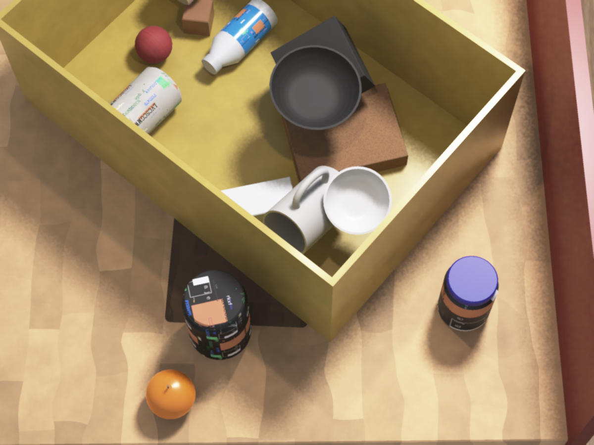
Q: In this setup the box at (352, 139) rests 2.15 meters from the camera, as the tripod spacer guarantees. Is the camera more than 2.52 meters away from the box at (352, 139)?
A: no
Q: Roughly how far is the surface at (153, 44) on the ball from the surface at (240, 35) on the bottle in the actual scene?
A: It comes to 0.15 meters.
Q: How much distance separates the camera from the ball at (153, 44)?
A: The depth is 2.2 meters.
